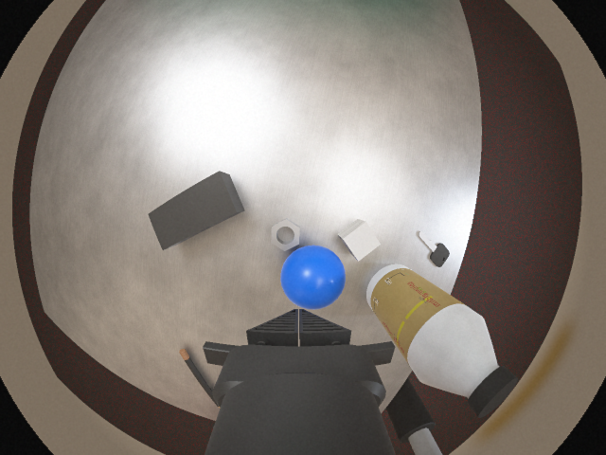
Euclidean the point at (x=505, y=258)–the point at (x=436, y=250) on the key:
174.8 centimeters
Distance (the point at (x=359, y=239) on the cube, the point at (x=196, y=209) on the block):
14.6 centimeters
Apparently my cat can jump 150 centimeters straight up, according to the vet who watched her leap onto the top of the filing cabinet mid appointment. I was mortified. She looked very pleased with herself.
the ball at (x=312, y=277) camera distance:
15.2 centimeters
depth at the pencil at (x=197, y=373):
21.6 centimeters
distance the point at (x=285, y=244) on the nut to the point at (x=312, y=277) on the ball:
5.1 centimeters
